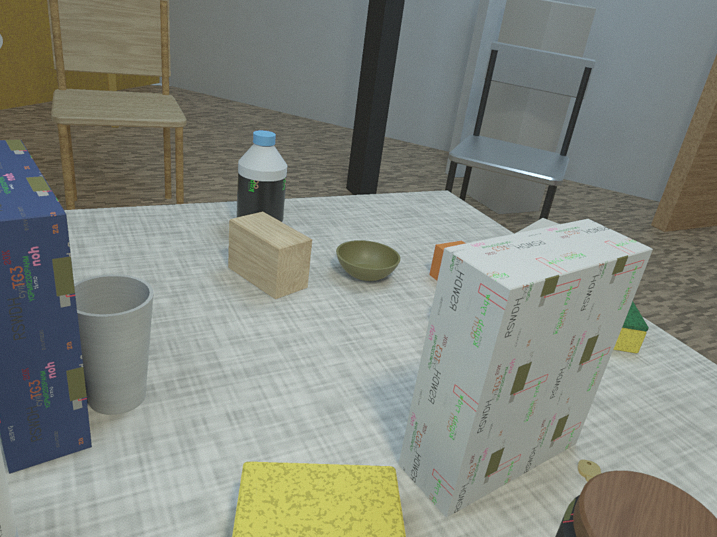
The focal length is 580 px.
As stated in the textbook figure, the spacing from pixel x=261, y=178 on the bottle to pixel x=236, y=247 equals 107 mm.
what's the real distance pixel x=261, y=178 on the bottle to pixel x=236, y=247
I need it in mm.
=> 107 mm
